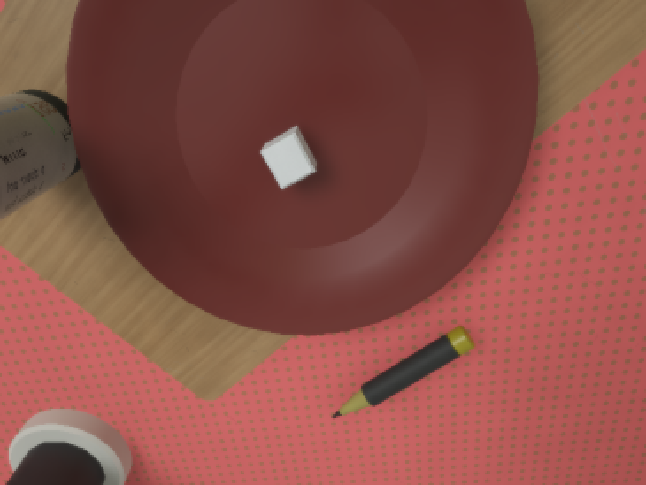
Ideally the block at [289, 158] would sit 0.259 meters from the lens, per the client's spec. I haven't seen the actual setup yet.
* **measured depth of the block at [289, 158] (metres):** 0.286
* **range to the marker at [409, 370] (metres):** 0.346
